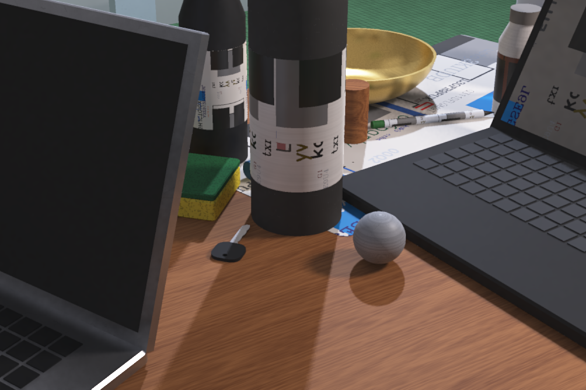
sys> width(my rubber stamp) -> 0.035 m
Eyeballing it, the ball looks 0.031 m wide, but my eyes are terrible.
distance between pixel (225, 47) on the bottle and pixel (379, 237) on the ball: 0.231 m
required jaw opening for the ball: 0.038 m
